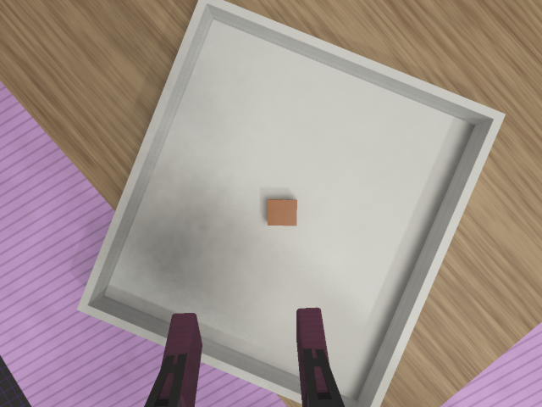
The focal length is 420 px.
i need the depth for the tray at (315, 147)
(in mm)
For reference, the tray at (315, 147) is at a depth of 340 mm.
340
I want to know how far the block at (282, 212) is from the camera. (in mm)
329
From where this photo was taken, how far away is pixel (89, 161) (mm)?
349
